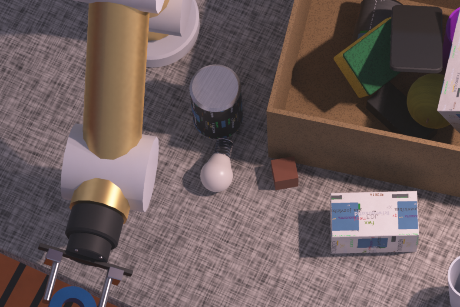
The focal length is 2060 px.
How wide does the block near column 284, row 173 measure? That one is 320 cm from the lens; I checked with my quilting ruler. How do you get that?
Distance from the camera = 320.0 cm (from the question)
Opposite edges: (272, 175), (296, 171)
Size in the image = √((296 - 272)² + (175 - 171)²) = 24 px
Actual size = distance from the camera × size in the image / focal length = 320.0 × 24 / 2060 = 3.7 cm
